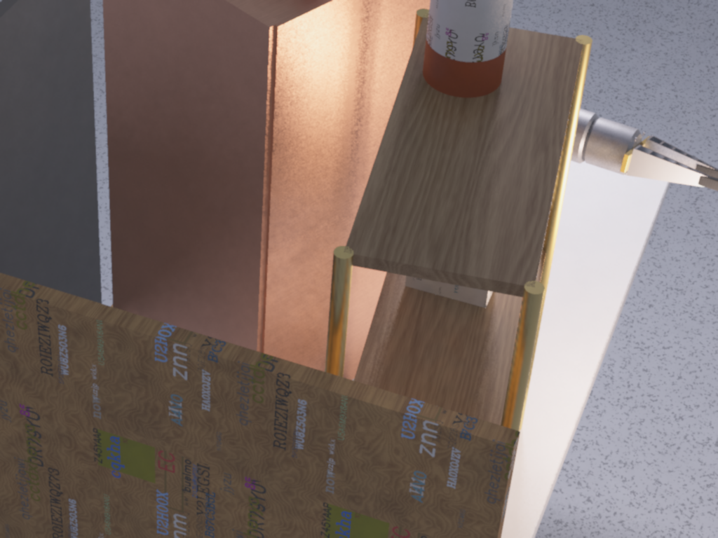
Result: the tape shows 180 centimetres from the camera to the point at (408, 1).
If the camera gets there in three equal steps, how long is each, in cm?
It works out to 60 centimetres.
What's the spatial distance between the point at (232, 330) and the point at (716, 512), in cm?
127 centimetres
